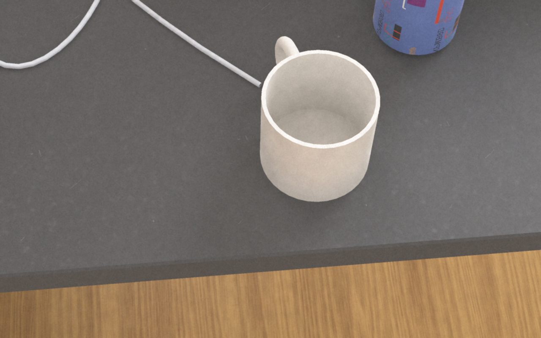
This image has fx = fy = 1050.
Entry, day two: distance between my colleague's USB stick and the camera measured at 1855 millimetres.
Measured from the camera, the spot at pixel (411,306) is 1717 millimetres away.
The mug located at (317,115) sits 846 millimetres from the camera.
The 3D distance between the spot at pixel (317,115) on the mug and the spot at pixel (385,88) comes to 65 millimetres.
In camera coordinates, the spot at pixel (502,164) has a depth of 831 millimetres.
